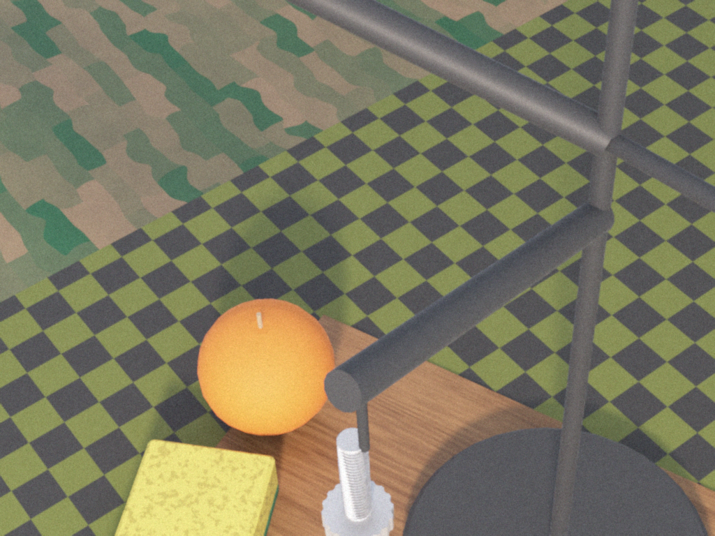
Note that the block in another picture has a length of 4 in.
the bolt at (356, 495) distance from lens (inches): 17.4
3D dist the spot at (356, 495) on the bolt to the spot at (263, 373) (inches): 11
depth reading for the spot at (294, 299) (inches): 32.8
